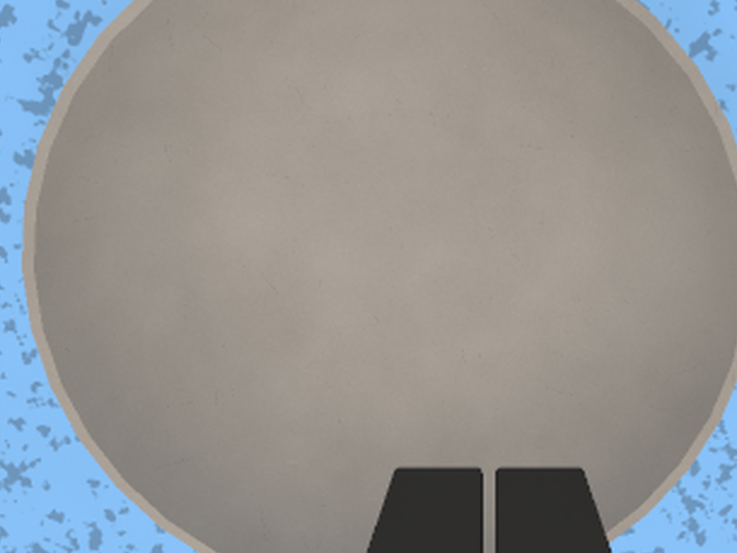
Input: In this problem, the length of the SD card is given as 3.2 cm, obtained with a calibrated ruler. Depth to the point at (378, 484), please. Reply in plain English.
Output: It's roughly 34.6 cm from the lens.
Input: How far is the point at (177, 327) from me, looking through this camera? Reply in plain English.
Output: The depth is 33.9 cm.
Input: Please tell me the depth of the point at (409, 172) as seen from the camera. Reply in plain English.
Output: 33 cm, roughly.
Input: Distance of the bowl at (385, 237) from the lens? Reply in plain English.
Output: 33.7 cm, roughly.
